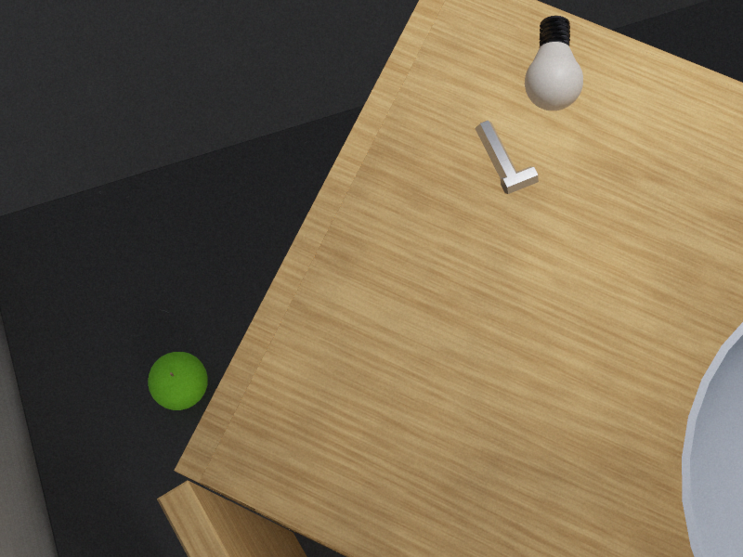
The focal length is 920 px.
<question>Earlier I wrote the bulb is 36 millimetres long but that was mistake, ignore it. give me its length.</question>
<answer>It's about 44 millimetres long.</answer>
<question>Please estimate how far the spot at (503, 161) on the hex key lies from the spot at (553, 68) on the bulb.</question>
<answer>Roughly 45 millimetres in a straight line.</answer>
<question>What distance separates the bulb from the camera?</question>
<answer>Maybe 400 millimetres.</answer>
